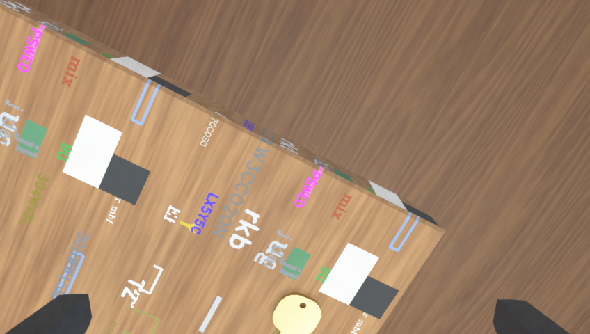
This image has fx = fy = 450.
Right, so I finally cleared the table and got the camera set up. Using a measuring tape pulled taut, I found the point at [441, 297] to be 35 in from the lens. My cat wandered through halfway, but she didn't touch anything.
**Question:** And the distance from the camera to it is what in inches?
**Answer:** 35 in

